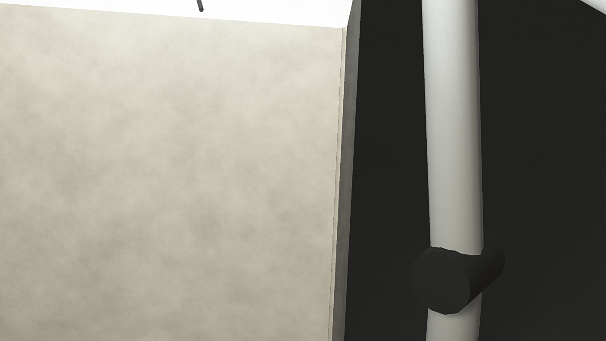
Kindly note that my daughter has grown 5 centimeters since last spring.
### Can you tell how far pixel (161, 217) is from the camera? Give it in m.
Approx. 2.62 m

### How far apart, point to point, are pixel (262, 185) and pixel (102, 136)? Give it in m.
Approx. 0.2 m

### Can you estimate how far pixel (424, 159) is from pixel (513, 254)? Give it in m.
Approx. 0.34 m

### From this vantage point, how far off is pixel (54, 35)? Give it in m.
Approx. 2.52 m

